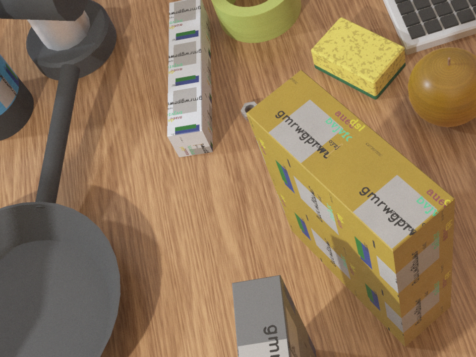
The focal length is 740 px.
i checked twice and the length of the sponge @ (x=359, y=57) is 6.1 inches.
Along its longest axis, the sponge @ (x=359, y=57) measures 6.1 inches.
